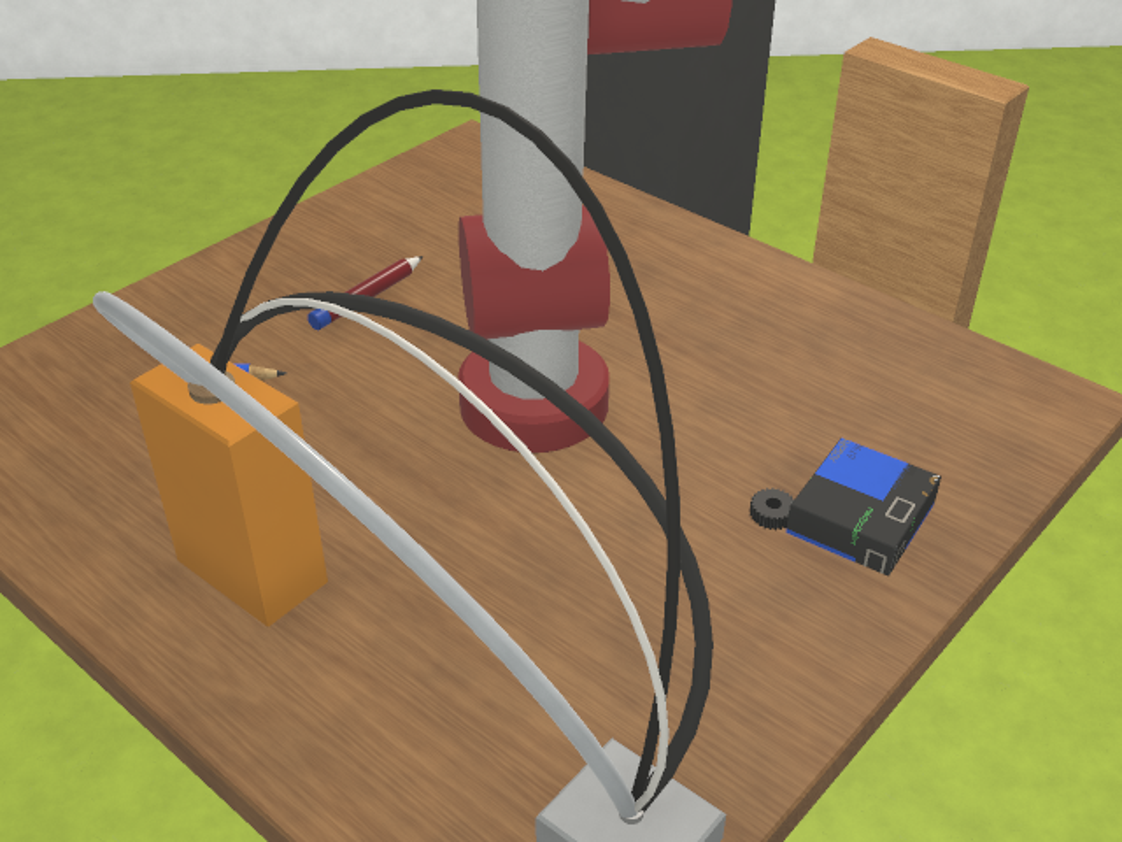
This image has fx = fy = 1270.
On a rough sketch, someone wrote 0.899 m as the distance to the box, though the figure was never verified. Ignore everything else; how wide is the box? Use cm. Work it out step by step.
Distance from the camera ~ 85.9 cm
Edges: (808, 480), (918, 527)
Apparent span = sqrt((918 - 808)**2 + (527 - 480)**2) = 120 px
Physical span = distance from the camera * apparent span / focal length = 85.9 * 120 / 1270 = 8.1 cm
